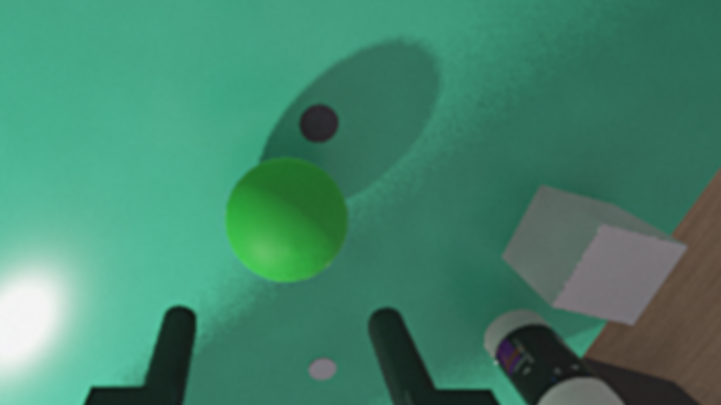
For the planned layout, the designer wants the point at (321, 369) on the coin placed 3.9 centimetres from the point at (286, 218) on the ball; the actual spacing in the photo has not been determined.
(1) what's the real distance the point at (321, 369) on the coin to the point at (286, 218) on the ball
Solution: 16.6 centimetres.
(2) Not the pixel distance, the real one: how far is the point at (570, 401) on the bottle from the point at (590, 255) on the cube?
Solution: 8.3 centimetres.
